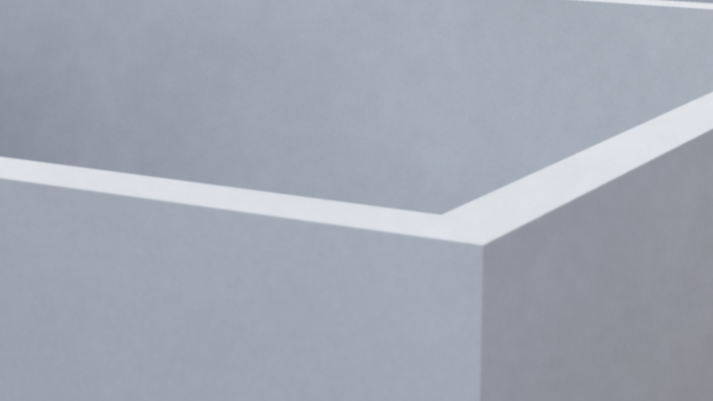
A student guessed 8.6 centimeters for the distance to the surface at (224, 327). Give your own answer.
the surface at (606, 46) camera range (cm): 36.9
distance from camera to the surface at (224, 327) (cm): 19.2
